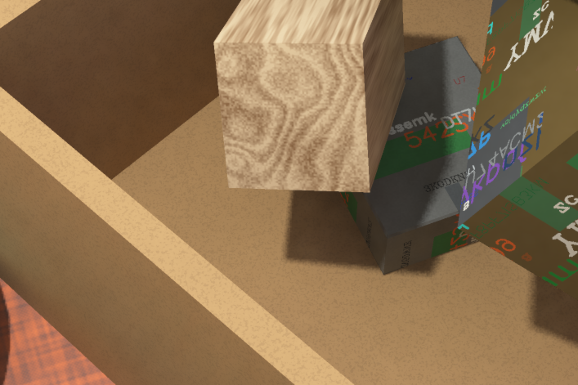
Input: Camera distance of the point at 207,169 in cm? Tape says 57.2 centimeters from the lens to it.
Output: The stated value is 57.2 centimeters.
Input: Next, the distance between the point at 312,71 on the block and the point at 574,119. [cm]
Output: Straight line: 8.8 centimeters.
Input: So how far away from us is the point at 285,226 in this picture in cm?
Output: 55.6 centimeters from the camera.
